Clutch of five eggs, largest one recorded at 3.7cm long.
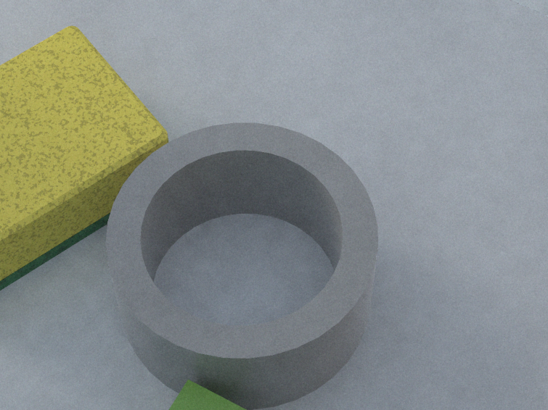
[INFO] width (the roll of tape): 10cm.
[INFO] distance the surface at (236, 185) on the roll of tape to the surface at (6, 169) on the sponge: 9.3cm.
